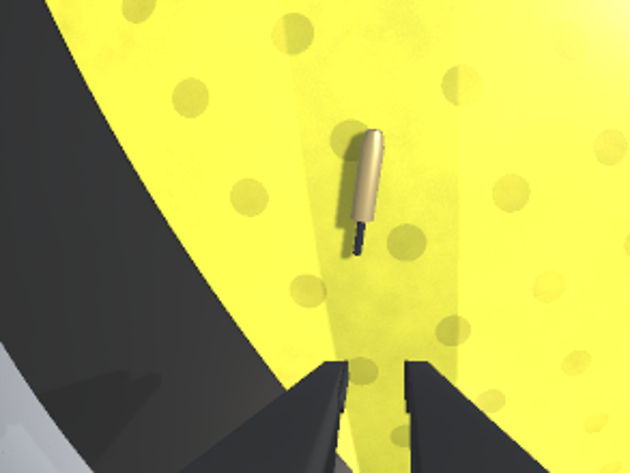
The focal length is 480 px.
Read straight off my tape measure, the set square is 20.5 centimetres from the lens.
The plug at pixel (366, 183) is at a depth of 20.5 centimetres.
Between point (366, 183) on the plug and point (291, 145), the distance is 3.9 centimetres.
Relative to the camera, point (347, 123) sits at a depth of 20.8 centimetres.
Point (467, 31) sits 18.6 centimetres from the camera.
